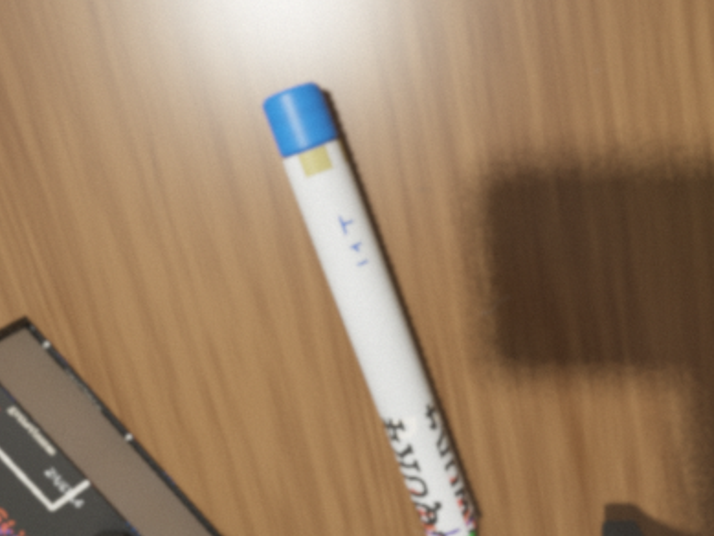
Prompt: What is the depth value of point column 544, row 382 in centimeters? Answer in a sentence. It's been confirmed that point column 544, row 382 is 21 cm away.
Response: In camera coordinates, point column 544, row 382 has a depth of 21 cm.

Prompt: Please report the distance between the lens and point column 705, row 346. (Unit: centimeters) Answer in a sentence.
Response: Relative to the camera, point column 705, row 346 sits at a depth of 20.2 cm.

